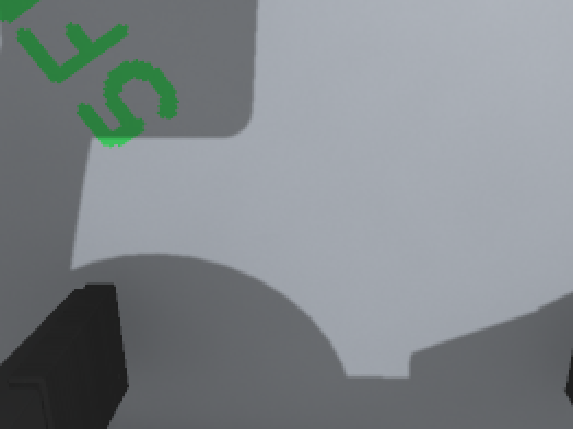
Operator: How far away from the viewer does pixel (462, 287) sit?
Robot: 10.7 cm
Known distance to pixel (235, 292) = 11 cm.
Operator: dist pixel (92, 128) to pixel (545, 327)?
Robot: 8.5 cm
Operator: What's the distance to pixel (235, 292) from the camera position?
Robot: 11 cm
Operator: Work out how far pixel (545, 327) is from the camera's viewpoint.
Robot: 10.4 cm
